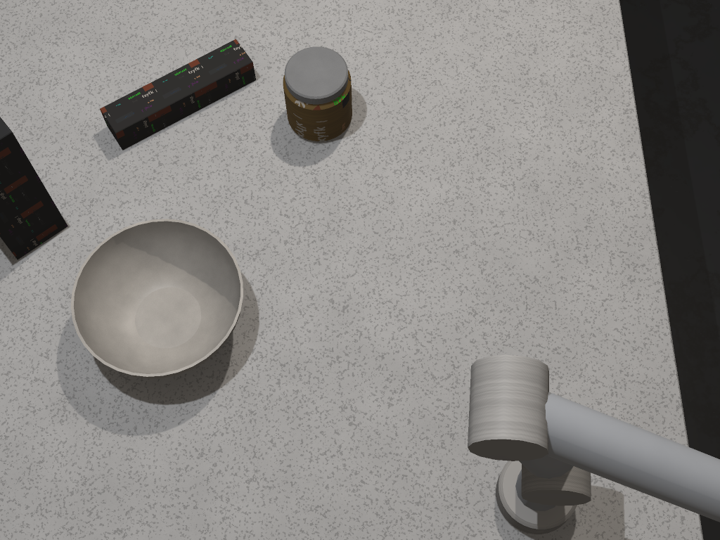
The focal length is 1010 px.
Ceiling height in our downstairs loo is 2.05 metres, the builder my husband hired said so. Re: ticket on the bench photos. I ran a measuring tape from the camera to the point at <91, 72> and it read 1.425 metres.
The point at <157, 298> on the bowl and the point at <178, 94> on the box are 0.283 metres apart.
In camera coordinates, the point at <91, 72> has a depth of 1.425 metres.
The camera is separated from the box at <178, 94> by 1.354 metres.
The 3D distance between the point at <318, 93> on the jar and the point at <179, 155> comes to 0.219 metres.
